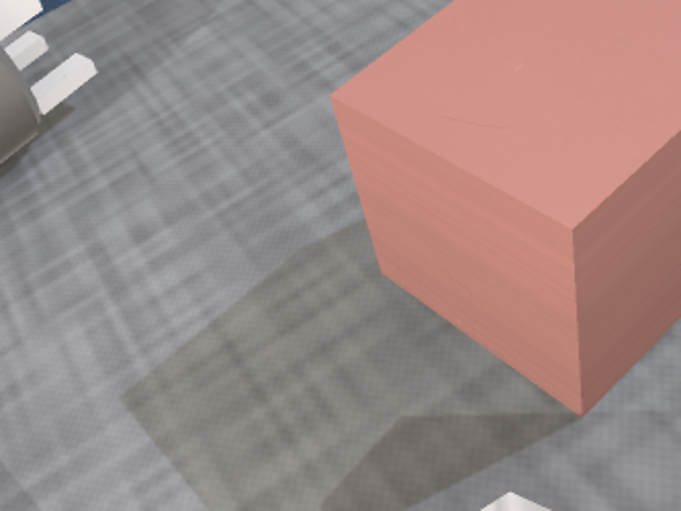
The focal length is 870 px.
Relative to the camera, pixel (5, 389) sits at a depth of 15cm.
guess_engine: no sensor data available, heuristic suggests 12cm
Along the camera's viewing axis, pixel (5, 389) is 15cm out.
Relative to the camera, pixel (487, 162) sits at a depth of 11cm.
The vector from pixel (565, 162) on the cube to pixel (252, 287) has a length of 7cm.
